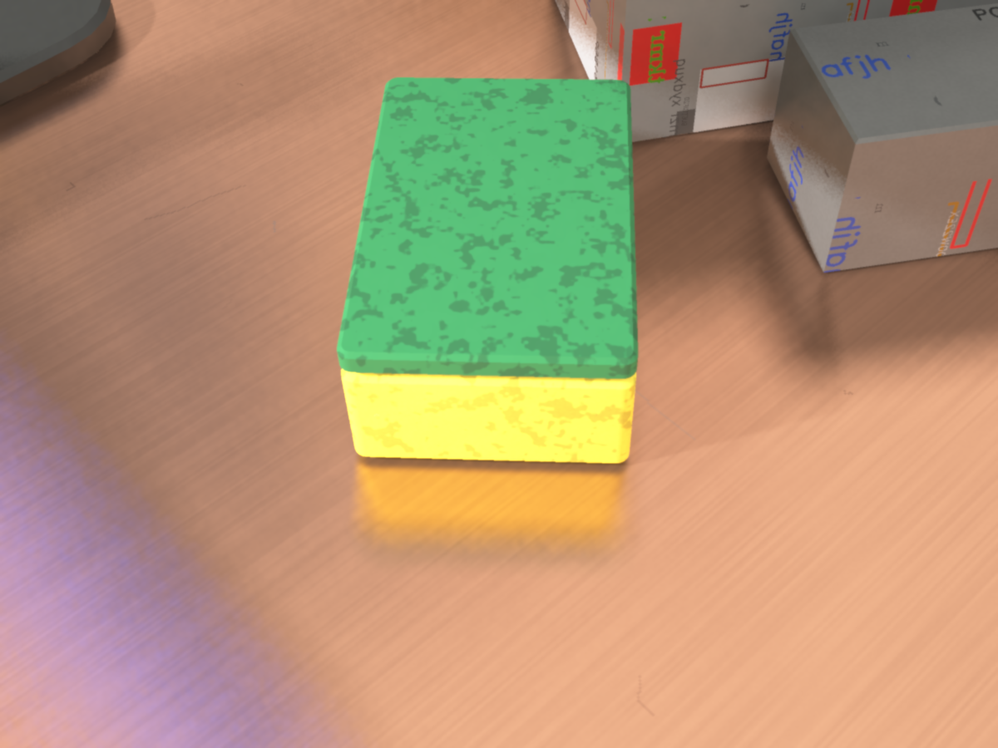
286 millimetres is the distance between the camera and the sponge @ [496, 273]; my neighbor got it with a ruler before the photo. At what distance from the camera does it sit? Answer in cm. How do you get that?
Depth ≈ 28.6 cm (given)
So the depth is 28.6 cm.
